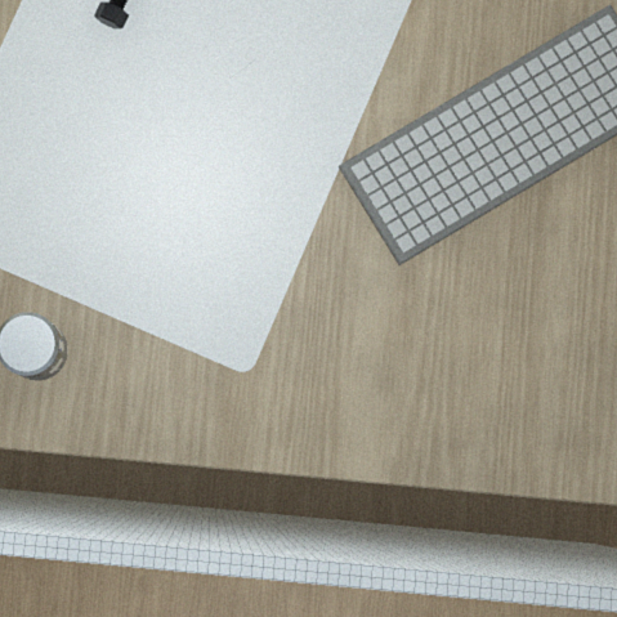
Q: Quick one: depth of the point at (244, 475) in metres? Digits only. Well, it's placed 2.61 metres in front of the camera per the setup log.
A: 2.61
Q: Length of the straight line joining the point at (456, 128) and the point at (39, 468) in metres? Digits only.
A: 1.03
